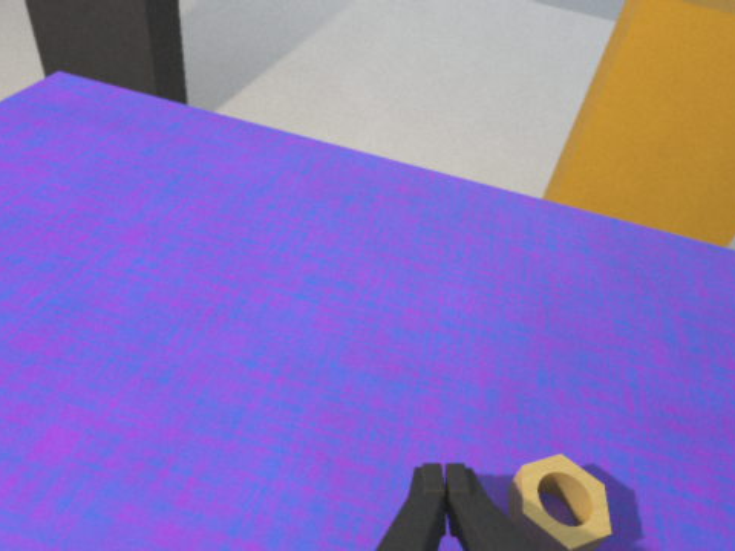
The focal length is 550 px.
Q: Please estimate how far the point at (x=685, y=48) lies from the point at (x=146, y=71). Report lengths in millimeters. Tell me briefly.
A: Roughly 1468 mm.
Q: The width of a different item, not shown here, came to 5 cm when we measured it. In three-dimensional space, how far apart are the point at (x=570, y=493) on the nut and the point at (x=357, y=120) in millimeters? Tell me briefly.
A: Estimated: 2181 mm.
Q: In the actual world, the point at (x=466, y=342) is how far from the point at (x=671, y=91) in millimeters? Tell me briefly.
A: Straight line: 1336 mm.
